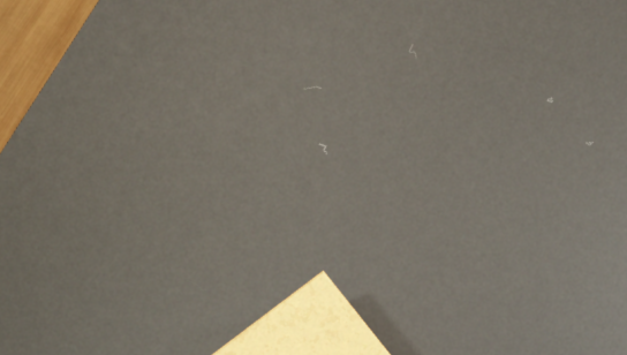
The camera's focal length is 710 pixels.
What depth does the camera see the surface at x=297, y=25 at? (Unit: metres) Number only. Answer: 0.321
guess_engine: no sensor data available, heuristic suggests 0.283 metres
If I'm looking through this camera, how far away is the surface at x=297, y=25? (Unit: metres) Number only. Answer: 0.321
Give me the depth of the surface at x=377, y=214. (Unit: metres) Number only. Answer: 0.282
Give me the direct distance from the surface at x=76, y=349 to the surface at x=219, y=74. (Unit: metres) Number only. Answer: 0.129
